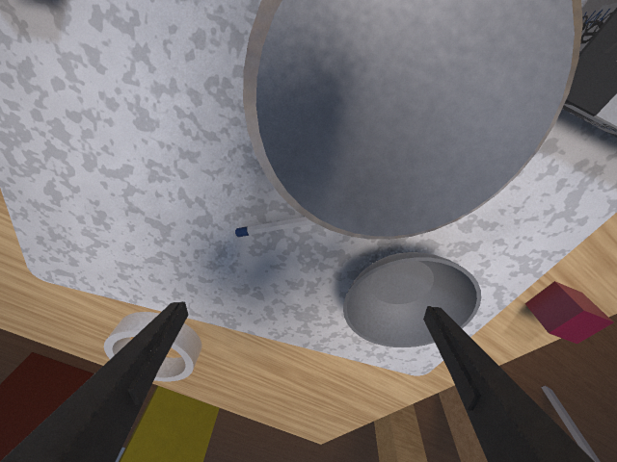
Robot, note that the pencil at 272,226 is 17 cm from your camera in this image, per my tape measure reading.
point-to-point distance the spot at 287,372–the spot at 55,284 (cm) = 22
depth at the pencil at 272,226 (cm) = 17
